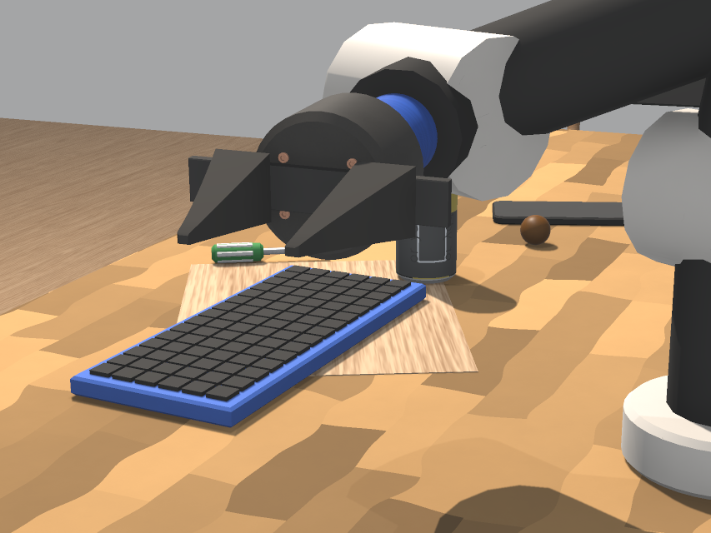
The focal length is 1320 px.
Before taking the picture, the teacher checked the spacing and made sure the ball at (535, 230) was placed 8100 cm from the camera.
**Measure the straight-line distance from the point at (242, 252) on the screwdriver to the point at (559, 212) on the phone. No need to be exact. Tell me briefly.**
Approximately 35 cm.

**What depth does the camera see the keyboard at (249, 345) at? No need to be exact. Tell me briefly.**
Somewhere near 95 cm.

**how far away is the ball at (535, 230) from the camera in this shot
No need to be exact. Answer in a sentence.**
8100 cm can't be right. It looks like about 125 cm.

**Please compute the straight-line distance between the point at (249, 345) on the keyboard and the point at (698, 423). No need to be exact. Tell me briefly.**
Somewhere around 33 cm.

